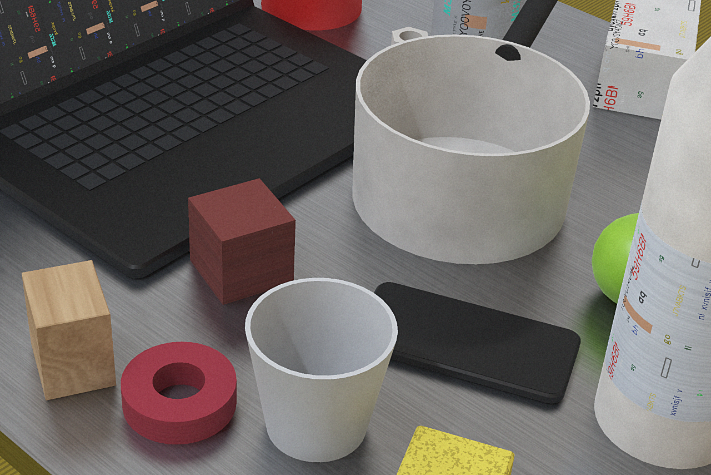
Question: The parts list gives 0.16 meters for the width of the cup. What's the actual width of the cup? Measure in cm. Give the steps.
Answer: Physical span = 16.0 cm (your figure)
No estimate is needed, so the answer is 16.0 cm.
